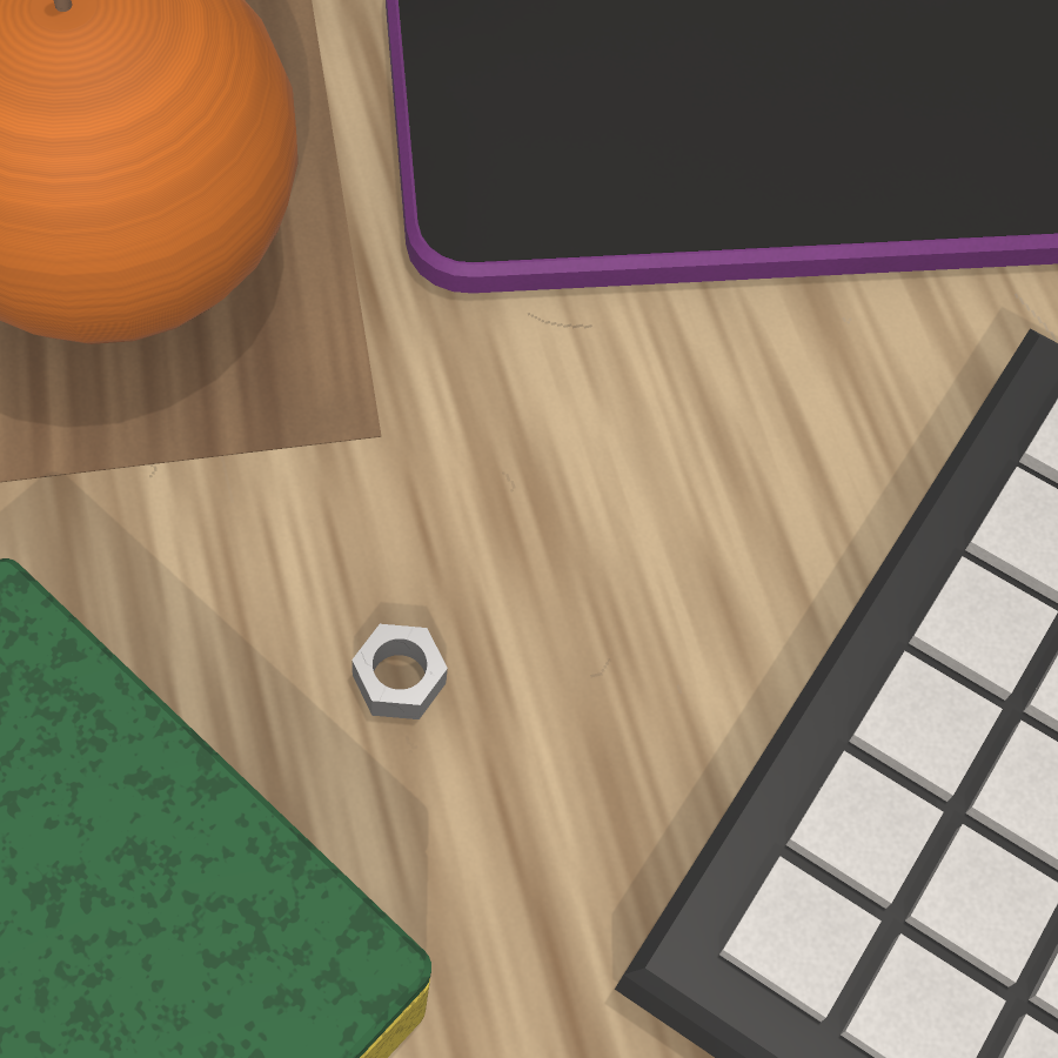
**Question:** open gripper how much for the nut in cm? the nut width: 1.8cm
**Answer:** 1.8

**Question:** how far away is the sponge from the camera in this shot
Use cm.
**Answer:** 28.9

